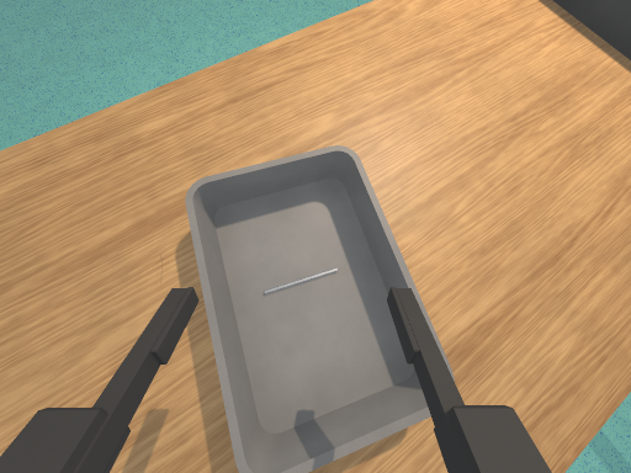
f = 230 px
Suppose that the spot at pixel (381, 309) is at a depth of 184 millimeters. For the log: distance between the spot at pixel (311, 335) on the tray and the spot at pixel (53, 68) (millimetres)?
1480 millimeters
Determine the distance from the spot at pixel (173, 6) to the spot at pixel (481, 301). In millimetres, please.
1613 millimeters
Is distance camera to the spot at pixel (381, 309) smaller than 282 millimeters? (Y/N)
Y
